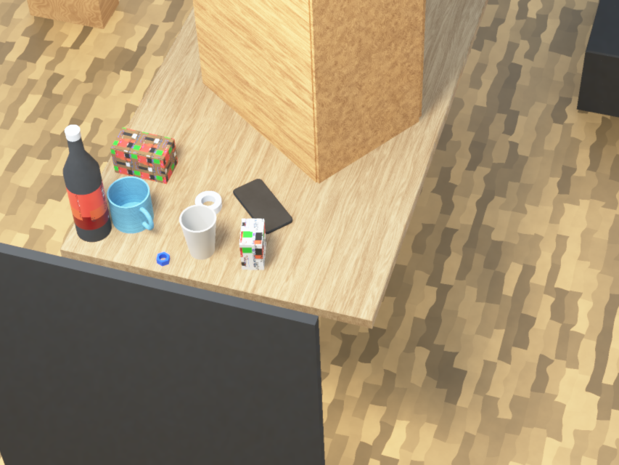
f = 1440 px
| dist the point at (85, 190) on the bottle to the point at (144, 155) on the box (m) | 0.2 |
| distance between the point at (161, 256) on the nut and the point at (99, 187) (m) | 0.2 |
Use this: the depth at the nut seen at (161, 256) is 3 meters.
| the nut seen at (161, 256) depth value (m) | 3 |
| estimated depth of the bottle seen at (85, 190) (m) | 2.9 |
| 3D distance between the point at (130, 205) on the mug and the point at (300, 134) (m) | 0.4 |
